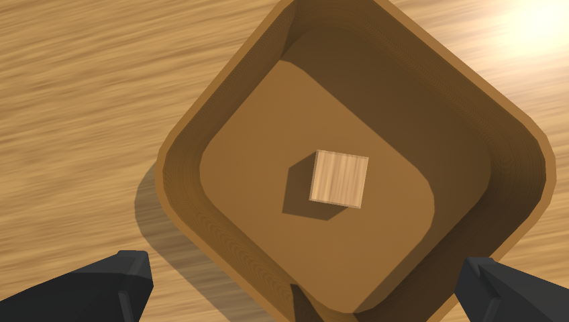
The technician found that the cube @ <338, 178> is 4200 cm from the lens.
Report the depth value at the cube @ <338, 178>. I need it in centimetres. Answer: It looks closer to 19.4 cm, so I'd double-check that 4200 cm.
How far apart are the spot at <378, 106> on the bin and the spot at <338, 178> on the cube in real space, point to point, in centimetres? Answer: 5.7 cm
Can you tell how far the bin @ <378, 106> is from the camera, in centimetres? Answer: 21.9 cm
